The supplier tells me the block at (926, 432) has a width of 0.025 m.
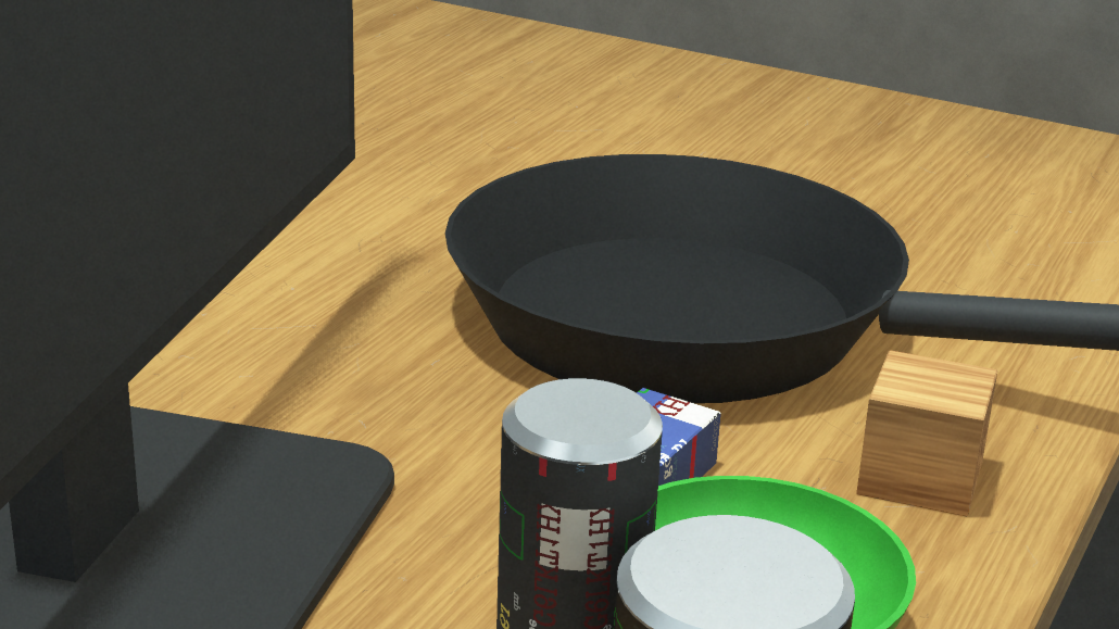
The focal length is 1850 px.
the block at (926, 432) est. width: 0.025 m
